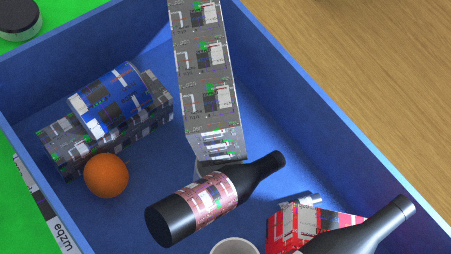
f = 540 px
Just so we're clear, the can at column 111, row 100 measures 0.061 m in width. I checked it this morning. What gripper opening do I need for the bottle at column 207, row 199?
0.05 m wide.
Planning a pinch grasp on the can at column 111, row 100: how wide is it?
0.061 m, going by the figure you gave.
